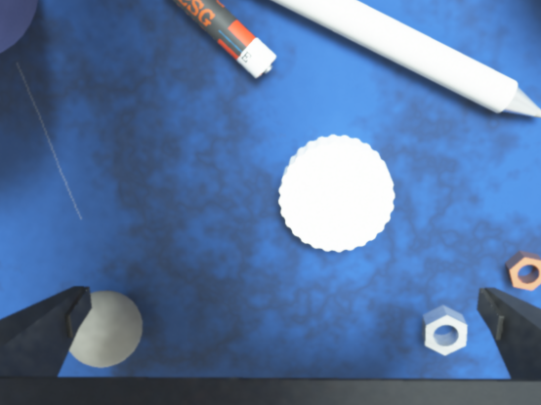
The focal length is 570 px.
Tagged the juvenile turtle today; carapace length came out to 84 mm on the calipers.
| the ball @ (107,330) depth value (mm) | 218 |
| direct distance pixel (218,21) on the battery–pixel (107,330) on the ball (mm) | 121 |
